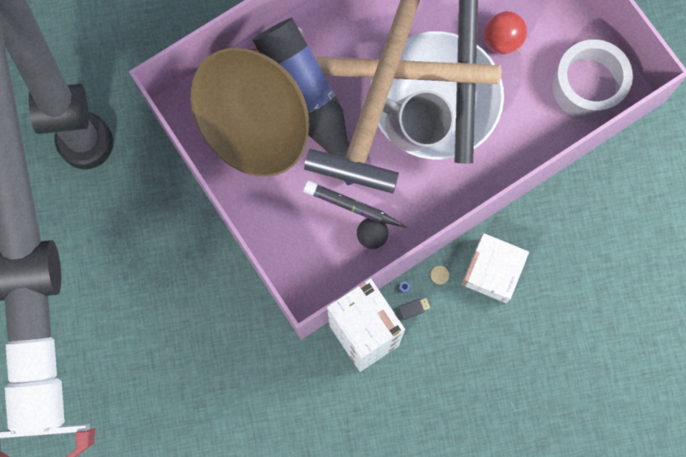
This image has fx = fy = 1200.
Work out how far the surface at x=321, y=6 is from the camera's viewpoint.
1.69 m
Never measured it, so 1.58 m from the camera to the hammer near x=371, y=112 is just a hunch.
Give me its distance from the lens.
1.46 m
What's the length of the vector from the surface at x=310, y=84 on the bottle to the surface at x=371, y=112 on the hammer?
0.13 m
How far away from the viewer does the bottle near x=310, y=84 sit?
1.55 m
